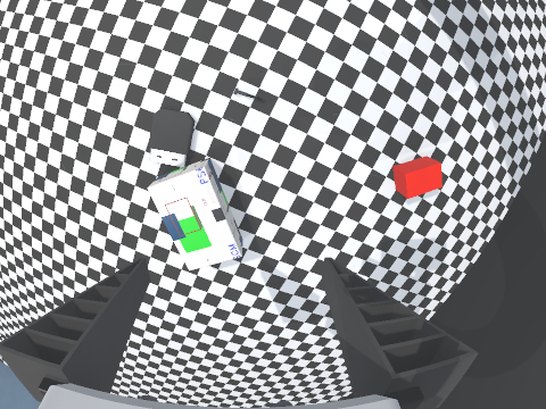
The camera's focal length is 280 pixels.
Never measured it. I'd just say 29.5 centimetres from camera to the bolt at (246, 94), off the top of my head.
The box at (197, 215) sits 21.9 centimetres from the camera.
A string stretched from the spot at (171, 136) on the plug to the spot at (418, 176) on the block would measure 21.5 centimetres.
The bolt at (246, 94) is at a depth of 21.1 centimetres.
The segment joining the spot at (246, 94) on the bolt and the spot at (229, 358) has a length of 32.7 centimetres.
